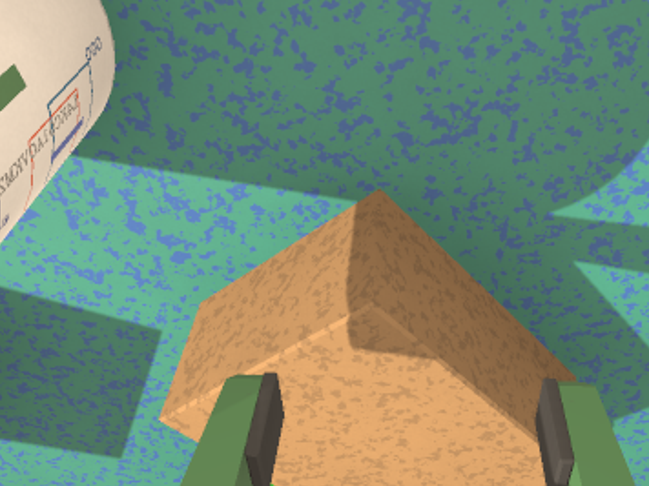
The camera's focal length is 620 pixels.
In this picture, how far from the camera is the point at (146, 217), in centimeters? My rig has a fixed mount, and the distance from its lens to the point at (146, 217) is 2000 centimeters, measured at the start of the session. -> About 16.9 centimeters, going by the photo. Is 2000 centimeters a typo?
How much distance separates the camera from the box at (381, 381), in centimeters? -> The box at (381, 381) sits about 14.2 centimeters away.
